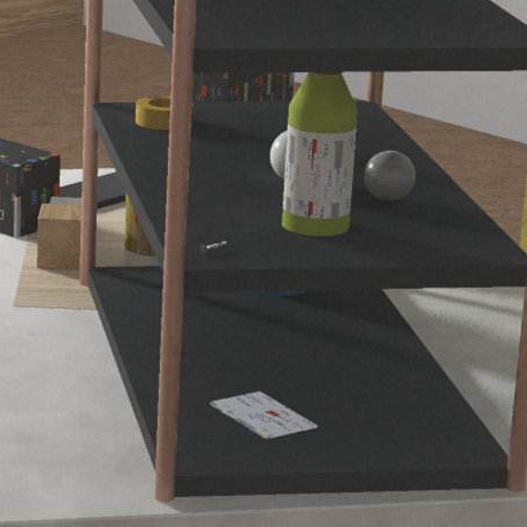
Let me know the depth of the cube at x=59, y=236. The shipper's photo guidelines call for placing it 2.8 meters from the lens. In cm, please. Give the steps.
Physical size ≈ 6.9 cm
Endpoints: (58, 268), (60, 203)
Size in the image = √((60 − 58)² + (268 − 203)²) = 65 px
Focal length ≈ 2070 px
Distance = focal length × physical size ÷ size in the image = 2070 × 6.9 ÷ 65 = 219.7 cm
